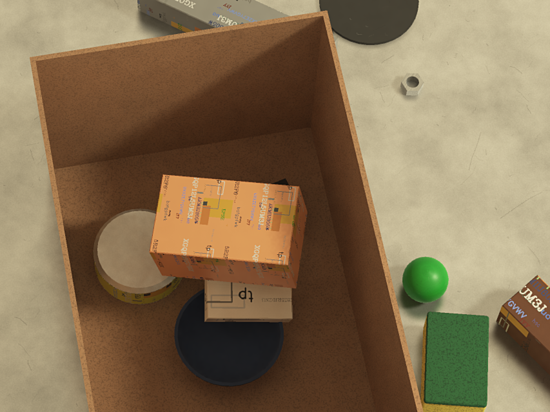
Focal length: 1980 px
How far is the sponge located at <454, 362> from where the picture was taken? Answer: 178 cm
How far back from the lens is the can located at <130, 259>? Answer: 181 cm
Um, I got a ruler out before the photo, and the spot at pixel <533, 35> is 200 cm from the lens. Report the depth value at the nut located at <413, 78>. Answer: 197 cm
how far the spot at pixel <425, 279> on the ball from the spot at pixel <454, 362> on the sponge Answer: 8 cm
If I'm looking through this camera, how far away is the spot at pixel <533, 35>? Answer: 200 cm
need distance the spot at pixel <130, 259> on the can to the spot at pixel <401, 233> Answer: 27 cm
